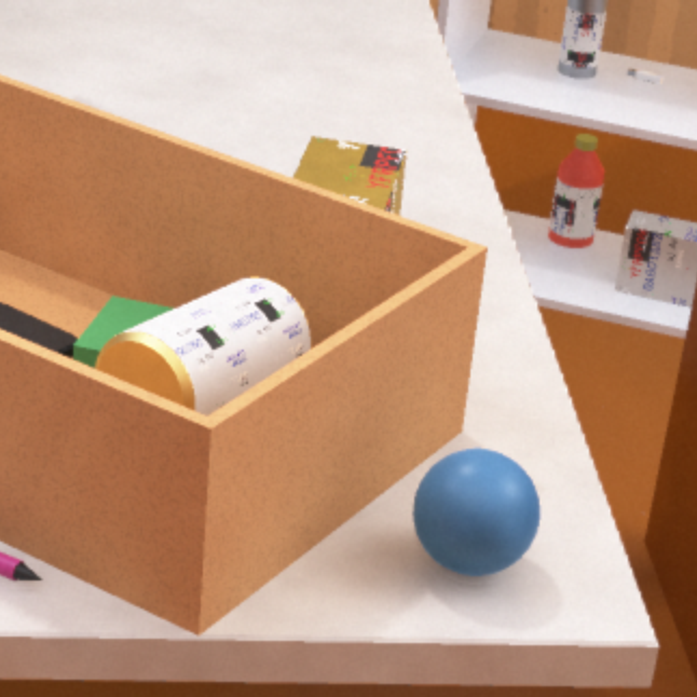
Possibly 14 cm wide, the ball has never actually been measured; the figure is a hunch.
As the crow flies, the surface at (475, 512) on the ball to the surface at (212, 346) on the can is 17.1 cm.
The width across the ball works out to 6.5 cm.
